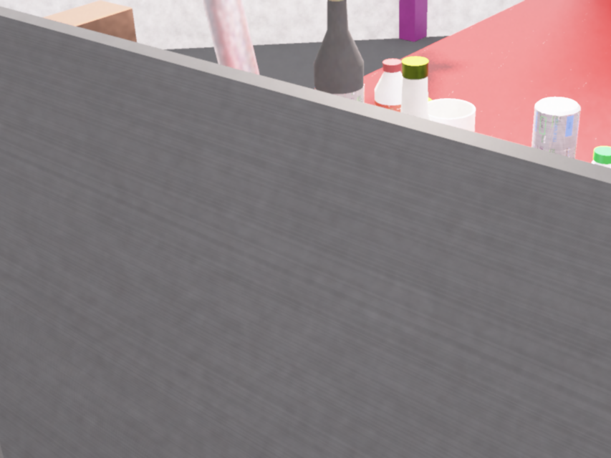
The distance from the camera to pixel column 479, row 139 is 631 mm.
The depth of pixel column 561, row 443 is 677 mm.
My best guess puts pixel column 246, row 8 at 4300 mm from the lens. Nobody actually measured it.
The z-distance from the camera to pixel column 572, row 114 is 1371 mm.
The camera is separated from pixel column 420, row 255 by 694 mm.
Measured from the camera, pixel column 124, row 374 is 1083 mm away.
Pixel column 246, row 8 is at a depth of 4453 mm.
